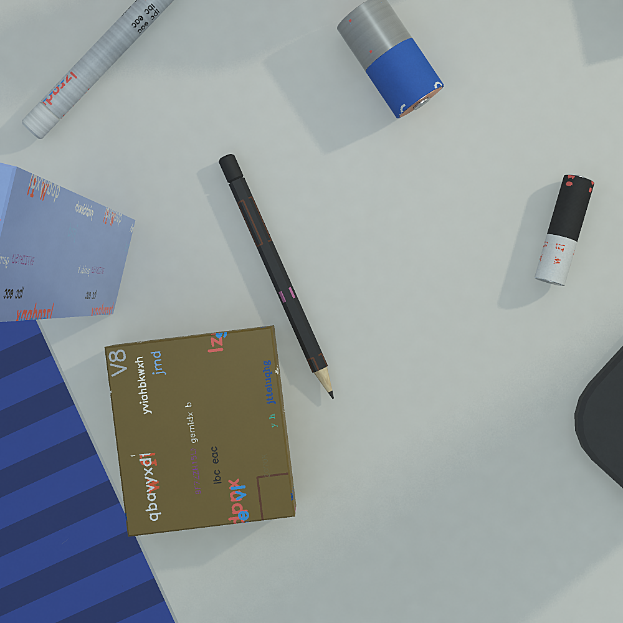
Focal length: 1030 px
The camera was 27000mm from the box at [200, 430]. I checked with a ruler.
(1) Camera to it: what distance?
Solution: That 27000mm doesn't fit this picture. I'd estimate 458mm.
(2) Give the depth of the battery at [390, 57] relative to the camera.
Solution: Estimated at 457mm.
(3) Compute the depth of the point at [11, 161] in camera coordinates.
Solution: Looks like 484mm.
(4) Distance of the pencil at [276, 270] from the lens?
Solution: About 477mm.
